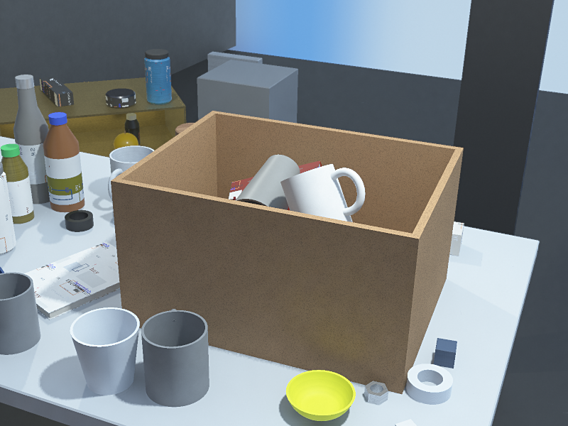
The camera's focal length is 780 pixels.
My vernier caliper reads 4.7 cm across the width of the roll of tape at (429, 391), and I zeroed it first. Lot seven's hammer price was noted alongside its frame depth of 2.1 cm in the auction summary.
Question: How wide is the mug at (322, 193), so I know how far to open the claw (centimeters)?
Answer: 5.6 cm

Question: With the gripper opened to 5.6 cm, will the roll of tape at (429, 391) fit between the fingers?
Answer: yep

